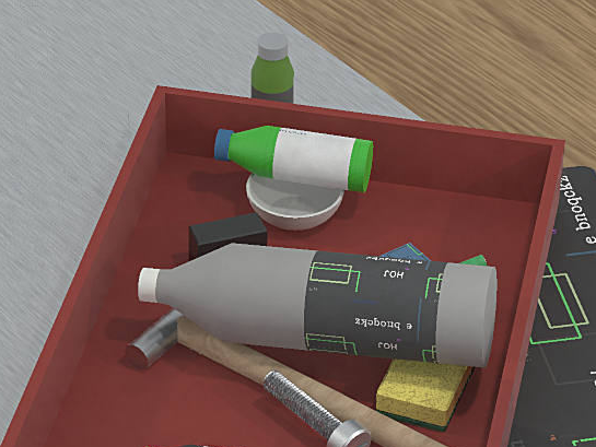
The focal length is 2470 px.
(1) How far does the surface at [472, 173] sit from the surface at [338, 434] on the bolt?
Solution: About 0.4m
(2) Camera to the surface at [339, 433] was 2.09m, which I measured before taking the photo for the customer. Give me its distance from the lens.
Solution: 2.09m
